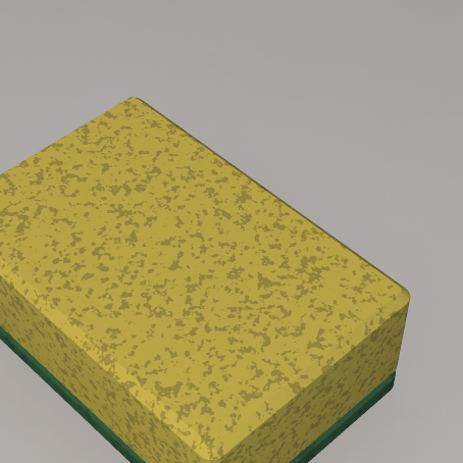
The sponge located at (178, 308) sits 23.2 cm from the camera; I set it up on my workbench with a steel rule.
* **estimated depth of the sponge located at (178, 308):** 23.2 cm
